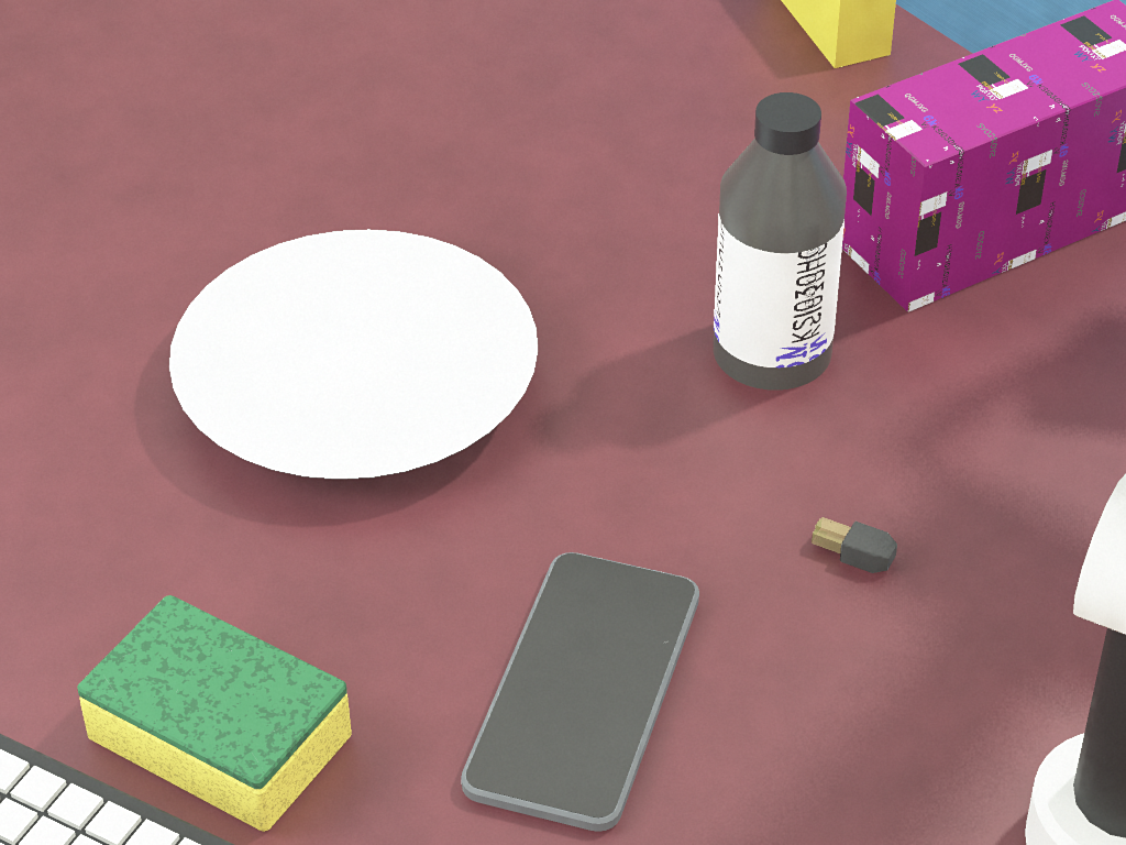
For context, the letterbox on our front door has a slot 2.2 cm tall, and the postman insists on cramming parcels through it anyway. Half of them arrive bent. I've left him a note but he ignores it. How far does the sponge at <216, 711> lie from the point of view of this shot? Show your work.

Physical size ≈ 10.3 cm
Opposite edges: (109, 652), (322, 766)
Size in pixels = √((322 − 109)² + (766 − 652)²) = 242 px
Focal length ≈ 2520 px
Depth = focal length × physical size / size in pixels = 2520 × 10.3 / 242 = 107.3 cm
